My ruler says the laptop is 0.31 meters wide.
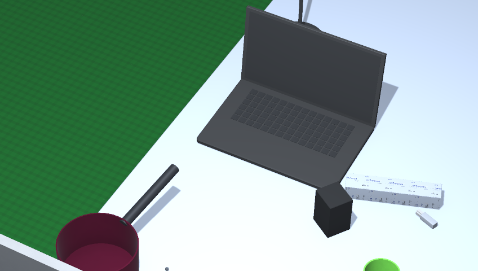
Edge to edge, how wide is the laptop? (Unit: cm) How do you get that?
True span = 31.0 cm (given)
There's nothing to calculate: the width is 31.0 cm.
